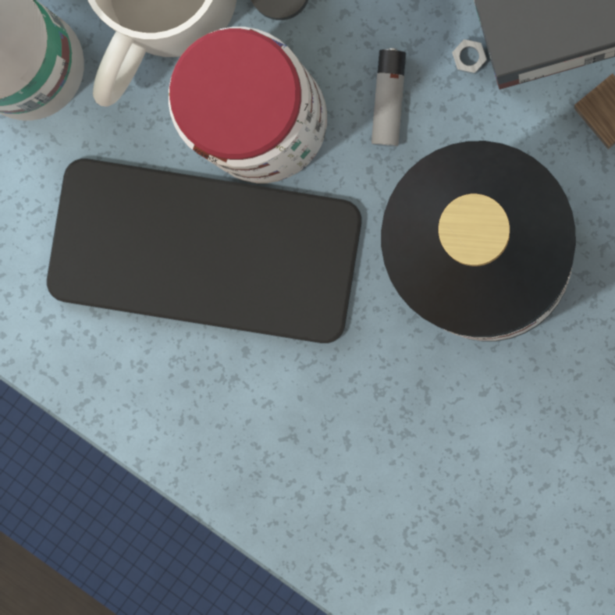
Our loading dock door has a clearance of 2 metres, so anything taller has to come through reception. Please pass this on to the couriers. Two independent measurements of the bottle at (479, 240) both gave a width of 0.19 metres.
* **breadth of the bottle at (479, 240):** 0.19 metres
